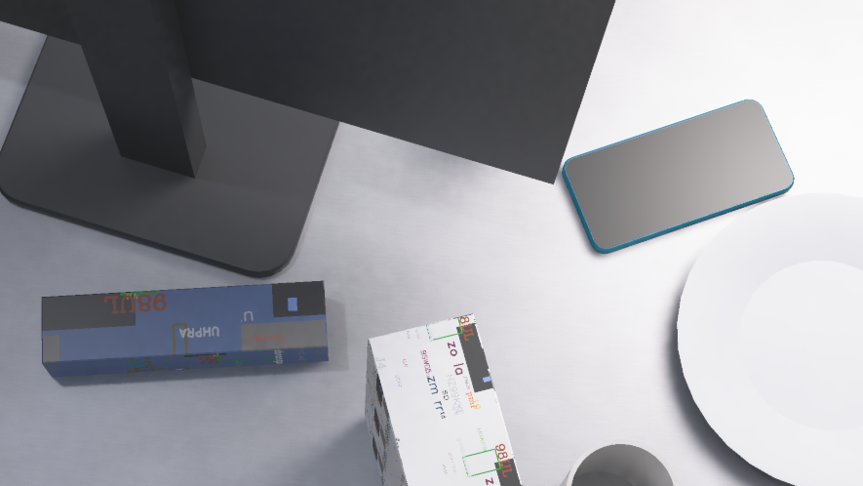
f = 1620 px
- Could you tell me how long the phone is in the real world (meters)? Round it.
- 0.15 m
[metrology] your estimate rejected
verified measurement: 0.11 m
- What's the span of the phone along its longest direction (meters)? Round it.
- 0.11 m
